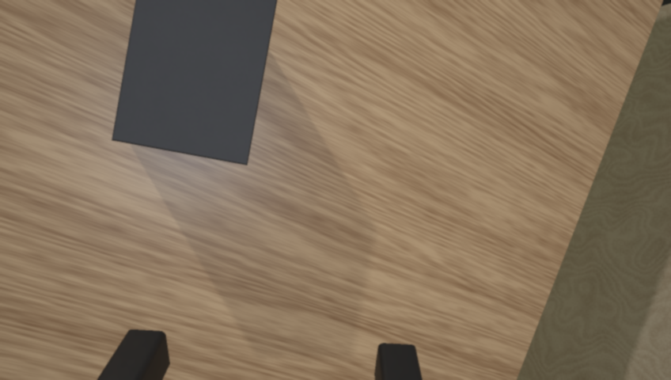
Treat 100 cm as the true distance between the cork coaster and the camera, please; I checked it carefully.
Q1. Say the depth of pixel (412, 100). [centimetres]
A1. Approximately 22 cm.

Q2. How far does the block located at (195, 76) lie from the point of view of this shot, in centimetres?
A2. Approximately 14 cm.

